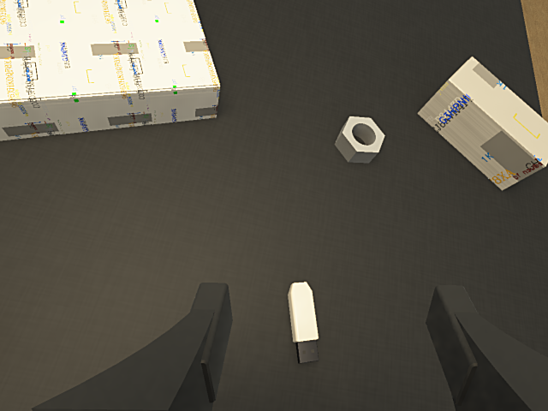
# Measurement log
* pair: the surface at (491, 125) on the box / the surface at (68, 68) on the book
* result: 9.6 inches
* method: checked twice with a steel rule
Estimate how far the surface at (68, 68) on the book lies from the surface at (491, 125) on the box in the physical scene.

It comes to 9.6 inches.

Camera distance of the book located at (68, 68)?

7 inches from the camera.

